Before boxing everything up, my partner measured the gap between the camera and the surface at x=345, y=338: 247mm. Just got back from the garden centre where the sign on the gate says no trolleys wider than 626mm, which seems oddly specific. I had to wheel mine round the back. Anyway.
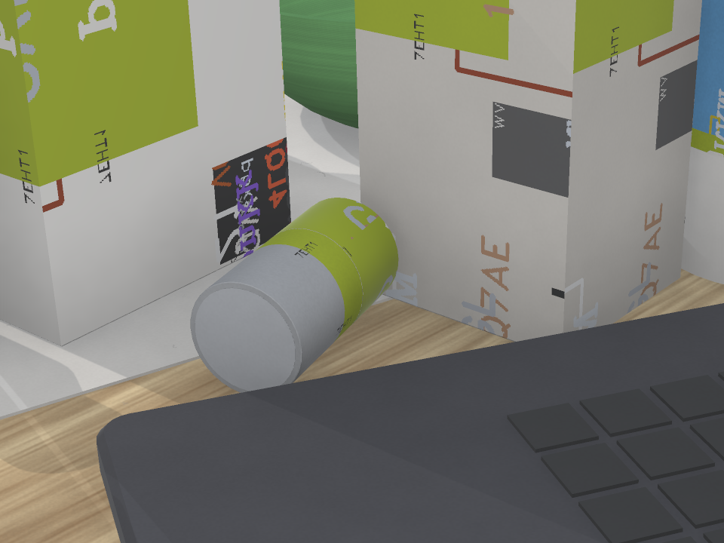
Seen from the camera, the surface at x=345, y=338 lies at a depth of 247mm.
